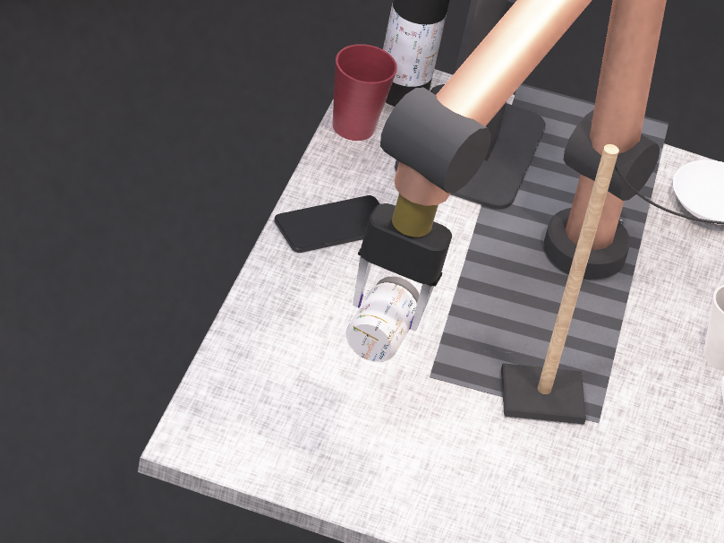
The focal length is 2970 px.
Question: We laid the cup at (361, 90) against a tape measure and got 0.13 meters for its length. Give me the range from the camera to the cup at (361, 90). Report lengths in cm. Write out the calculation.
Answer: Real size = 13.0 cm (given)
Endpoints: (361, 140), (367, 45)
Size in pixels = √((367 - 361)² + (140 - 45)²) = 95 px
Distance = focal length · real size / size in pixels = 2970 · 13.0 / 95 = 406.4 cm
